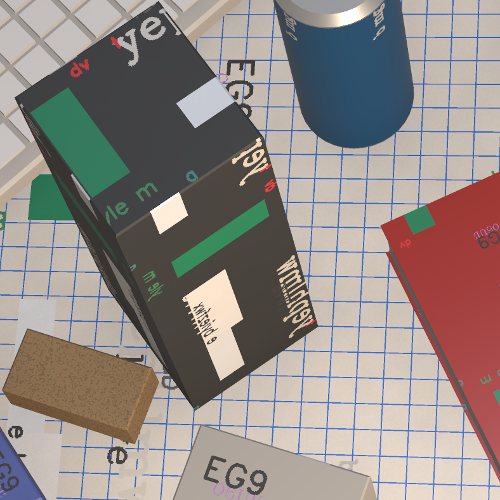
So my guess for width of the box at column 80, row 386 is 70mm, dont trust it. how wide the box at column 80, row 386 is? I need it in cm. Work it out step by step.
Depth ≈ 116.0 cm
Edges: (68, 422), (92, 349)
Size in the image = √((92 − 68)² + (422 − 349)²) = 77 px
Focal length ≈ 2600 px
True size = depth × size in the image ÷ focal length = 116.0 × 77 ÷ 2600 = 3.4 cm
